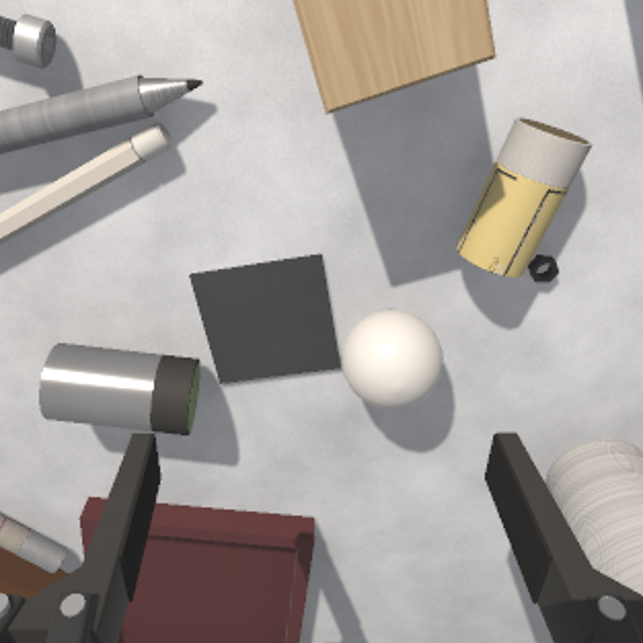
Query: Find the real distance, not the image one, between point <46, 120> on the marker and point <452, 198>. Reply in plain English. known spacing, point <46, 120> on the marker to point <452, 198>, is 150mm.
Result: It's 150mm, as stated.
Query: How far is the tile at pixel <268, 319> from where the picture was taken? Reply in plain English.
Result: It's 252mm away.
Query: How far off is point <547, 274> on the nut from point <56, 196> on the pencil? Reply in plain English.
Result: Straight line: 193mm.
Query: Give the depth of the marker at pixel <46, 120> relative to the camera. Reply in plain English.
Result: Depth: 196mm.
